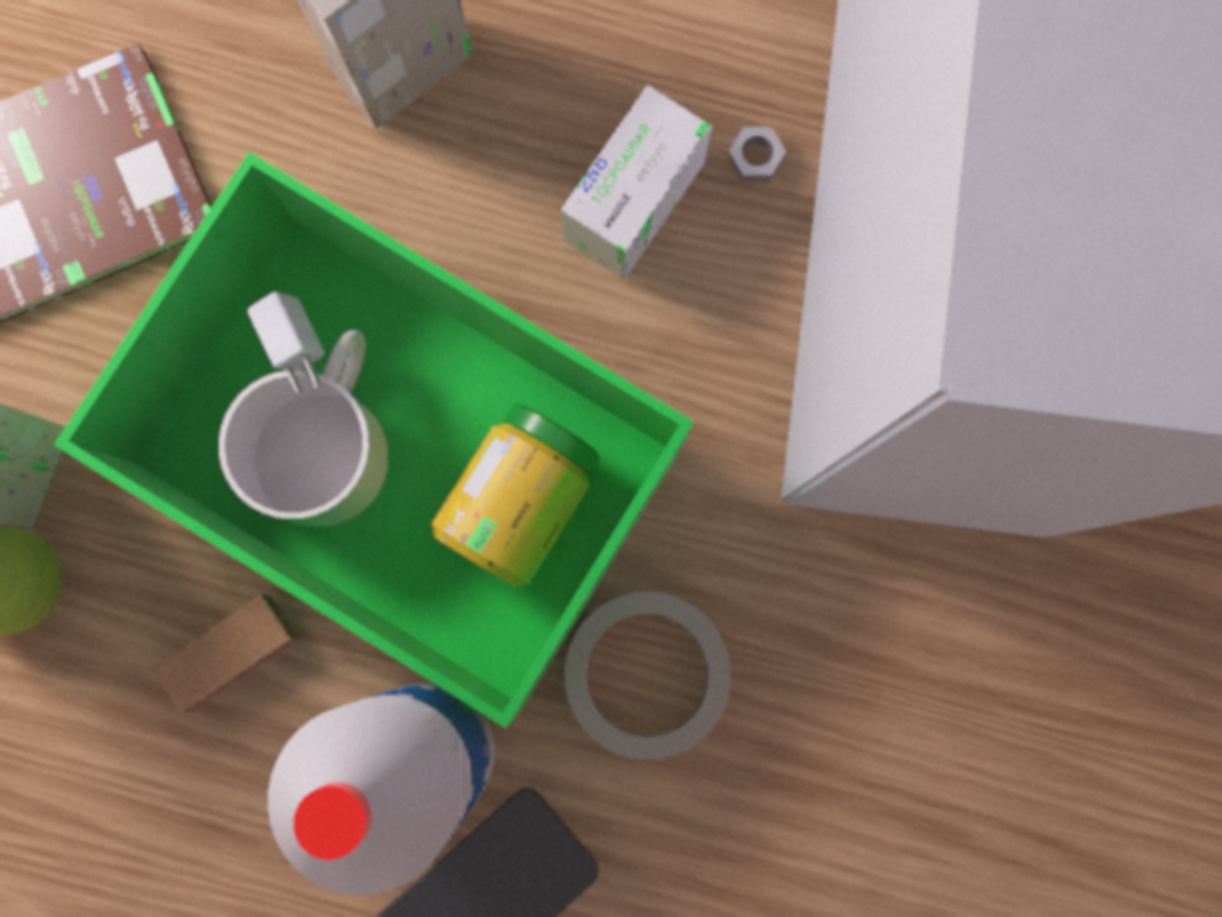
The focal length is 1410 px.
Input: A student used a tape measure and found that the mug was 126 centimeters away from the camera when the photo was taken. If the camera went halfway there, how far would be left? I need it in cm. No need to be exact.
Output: 63 centimeters
